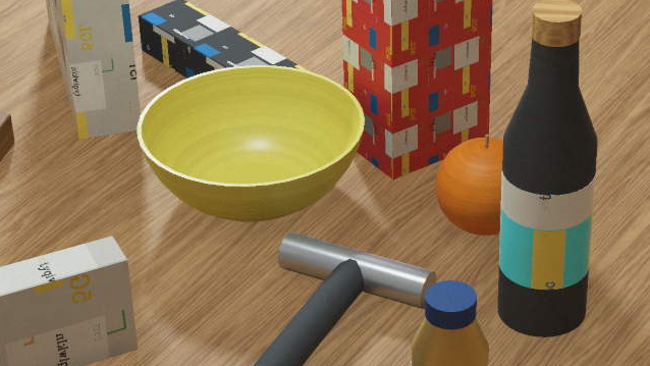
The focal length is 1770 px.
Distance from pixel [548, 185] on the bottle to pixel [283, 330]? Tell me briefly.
My estimate is 7.8in.
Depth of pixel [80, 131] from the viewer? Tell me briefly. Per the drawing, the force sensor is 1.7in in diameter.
Pixel [80, 131] sits about 55.4in away.
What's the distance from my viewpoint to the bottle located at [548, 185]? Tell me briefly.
44.2in.
